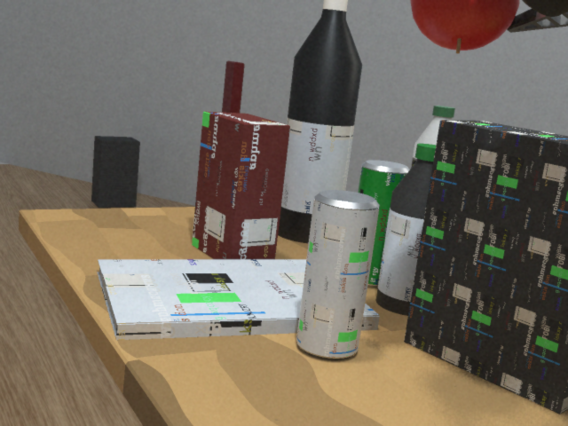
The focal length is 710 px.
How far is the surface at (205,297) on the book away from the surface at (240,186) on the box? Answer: 6.1 inches
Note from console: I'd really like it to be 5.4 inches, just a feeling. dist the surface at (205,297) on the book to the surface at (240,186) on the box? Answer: 6.1 inches
